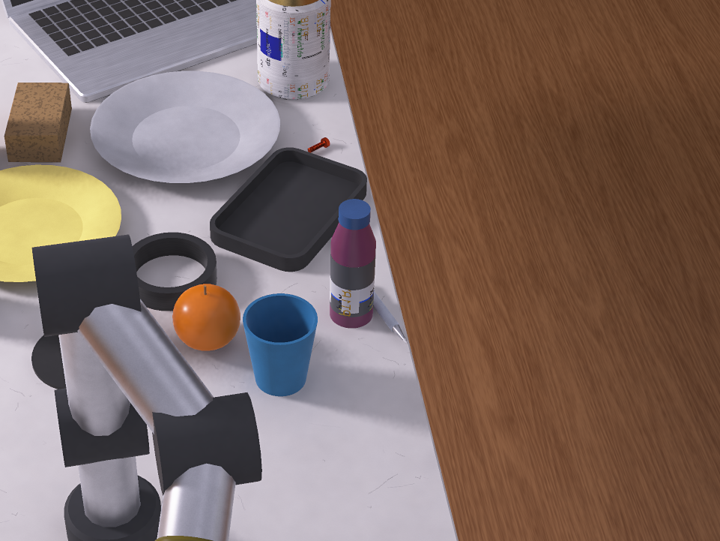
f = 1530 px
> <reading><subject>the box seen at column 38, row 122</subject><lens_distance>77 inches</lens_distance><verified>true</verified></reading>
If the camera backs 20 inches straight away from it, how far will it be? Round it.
97 inches
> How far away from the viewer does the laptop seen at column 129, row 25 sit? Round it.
86 inches
